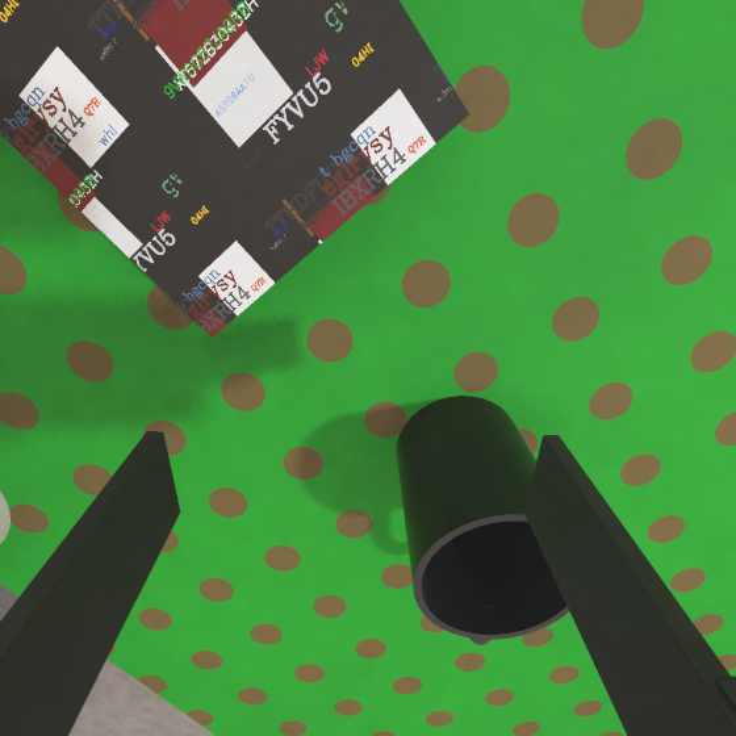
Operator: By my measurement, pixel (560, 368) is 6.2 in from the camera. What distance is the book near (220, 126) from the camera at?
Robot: The depth is 4.4 in.
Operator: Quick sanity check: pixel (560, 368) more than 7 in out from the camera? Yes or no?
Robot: no
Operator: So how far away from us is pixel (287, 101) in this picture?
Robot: The depth is 4.3 in.
